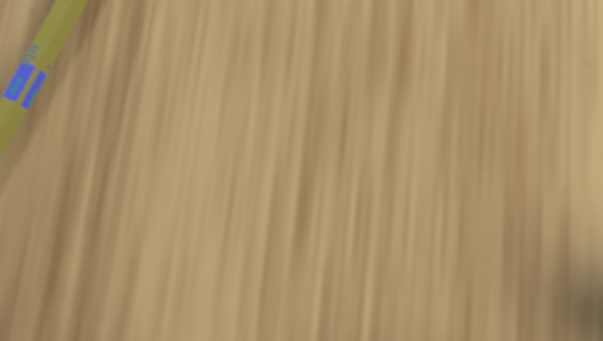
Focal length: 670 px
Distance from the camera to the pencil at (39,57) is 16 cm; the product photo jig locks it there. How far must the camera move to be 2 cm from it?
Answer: 14 cm
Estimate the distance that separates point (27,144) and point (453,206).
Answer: 10.5 cm
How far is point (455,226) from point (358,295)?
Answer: 2.8 cm
